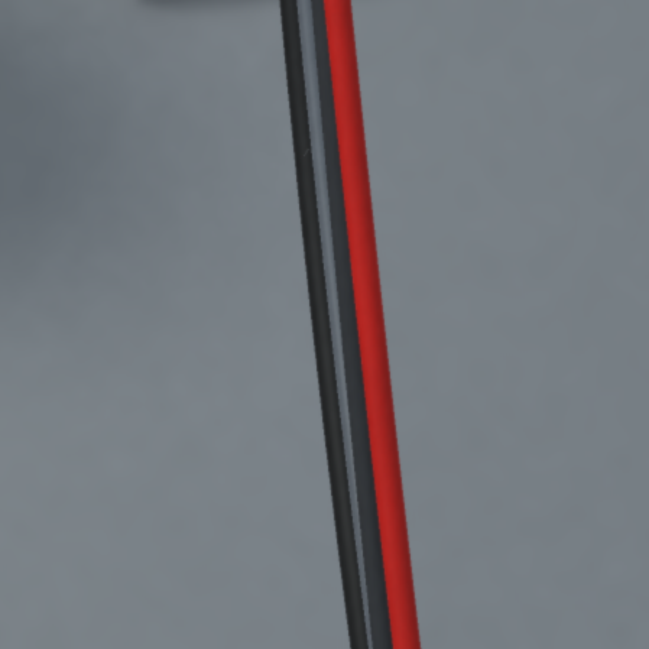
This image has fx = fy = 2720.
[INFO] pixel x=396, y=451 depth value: 15 in
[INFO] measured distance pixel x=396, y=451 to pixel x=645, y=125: 12 in
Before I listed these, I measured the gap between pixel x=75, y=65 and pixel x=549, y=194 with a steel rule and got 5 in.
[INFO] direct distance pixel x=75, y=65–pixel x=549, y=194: 5 in
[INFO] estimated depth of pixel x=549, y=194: 28 in
